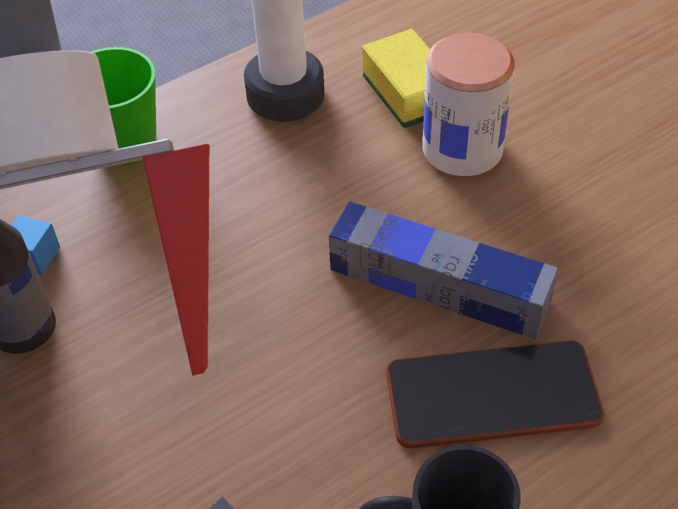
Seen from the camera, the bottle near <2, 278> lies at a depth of 75.5 centimeters.
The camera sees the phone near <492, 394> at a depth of 77.8 centimeters.
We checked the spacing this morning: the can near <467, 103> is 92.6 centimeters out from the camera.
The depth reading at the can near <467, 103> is 92.6 centimeters.
